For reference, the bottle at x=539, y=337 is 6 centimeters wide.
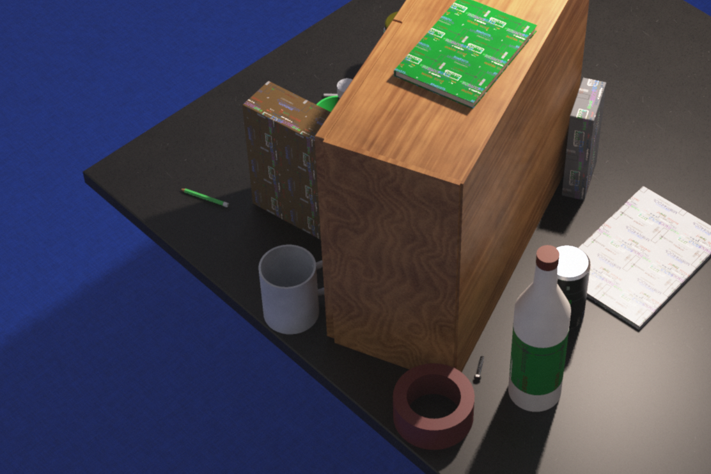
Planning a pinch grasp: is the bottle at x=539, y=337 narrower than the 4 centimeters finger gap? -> No.
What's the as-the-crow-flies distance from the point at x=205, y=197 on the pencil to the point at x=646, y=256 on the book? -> 57 centimeters.
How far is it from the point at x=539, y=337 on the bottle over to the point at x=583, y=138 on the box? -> 34 centimeters.
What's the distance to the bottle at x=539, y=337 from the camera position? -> 175 centimeters.
